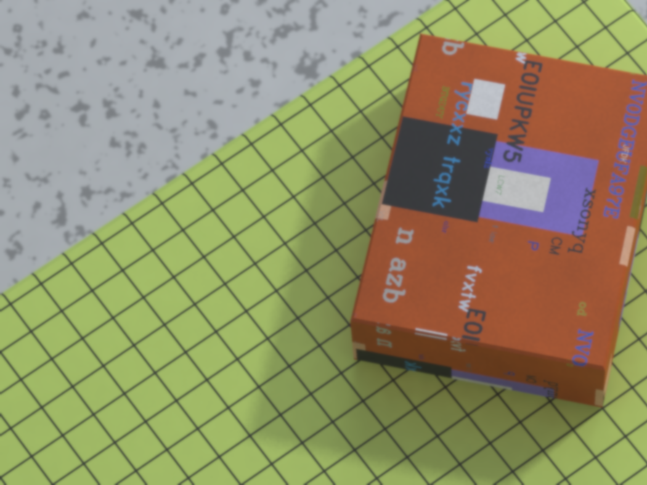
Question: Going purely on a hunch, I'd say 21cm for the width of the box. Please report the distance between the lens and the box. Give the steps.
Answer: Actual size ≈ 6.7 cm
Opposite edges: (381, 192), (636, 245)
Apparent size = √((636 - 381)² + (245 - 192)²) = 260 px
Focal length ≈ 3740 px
Depth = focal length · actual size / apparent size = 3740 · 6.7 / 260 = 96.4 cm
